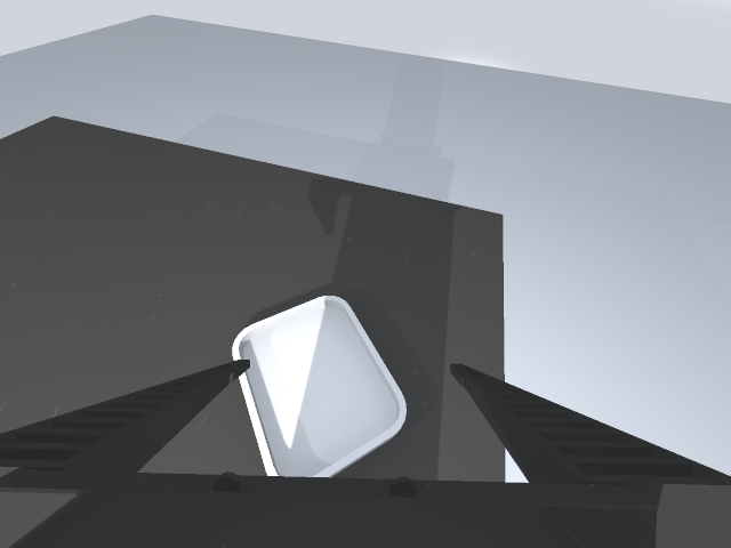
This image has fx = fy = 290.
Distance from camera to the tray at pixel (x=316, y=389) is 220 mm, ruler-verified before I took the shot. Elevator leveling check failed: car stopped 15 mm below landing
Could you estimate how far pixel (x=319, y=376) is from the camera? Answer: 226 mm from the camera.
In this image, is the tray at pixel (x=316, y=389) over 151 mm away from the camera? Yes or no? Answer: Yes.
